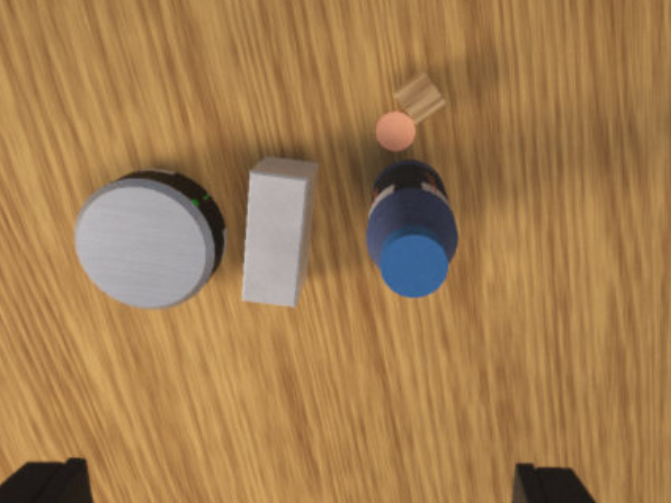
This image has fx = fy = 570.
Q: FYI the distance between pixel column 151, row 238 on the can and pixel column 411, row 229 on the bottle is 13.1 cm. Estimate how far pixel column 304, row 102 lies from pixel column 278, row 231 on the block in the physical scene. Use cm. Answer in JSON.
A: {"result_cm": 6.1}
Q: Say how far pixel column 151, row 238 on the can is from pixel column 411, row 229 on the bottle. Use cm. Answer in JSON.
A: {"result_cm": 13.1}
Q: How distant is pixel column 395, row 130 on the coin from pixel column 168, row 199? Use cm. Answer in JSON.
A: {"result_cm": 10.6}
